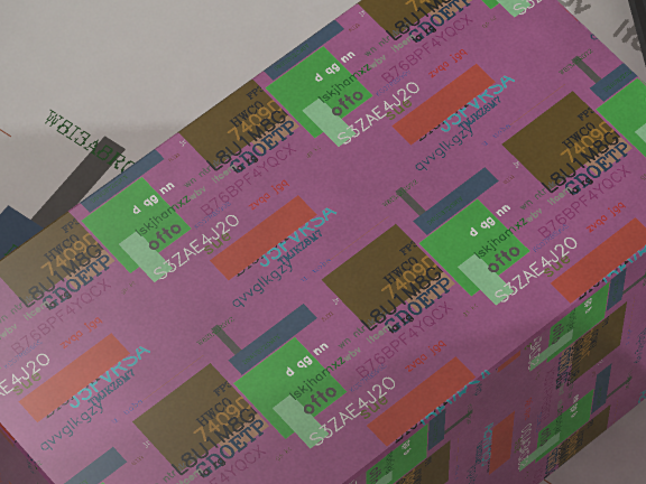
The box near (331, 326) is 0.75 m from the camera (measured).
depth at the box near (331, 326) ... 0.75 m
